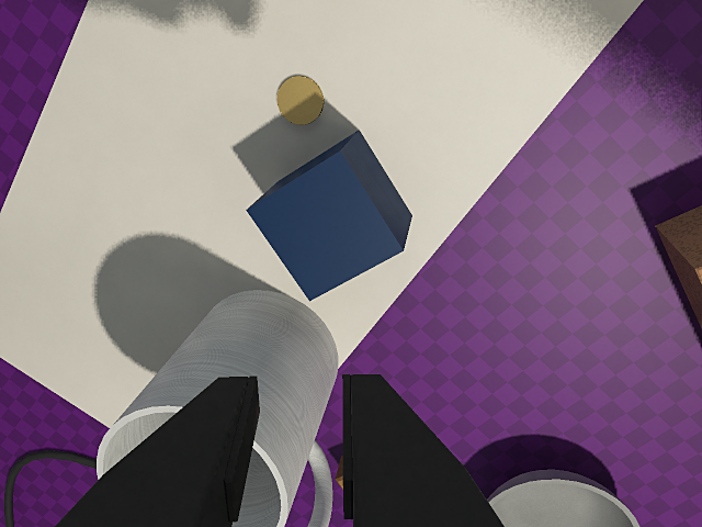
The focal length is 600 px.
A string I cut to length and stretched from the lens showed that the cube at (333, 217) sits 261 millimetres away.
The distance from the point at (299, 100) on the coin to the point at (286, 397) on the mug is 143 millimetres.
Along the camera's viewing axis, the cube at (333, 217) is 261 millimetres out.
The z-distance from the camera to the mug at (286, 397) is 272 millimetres.
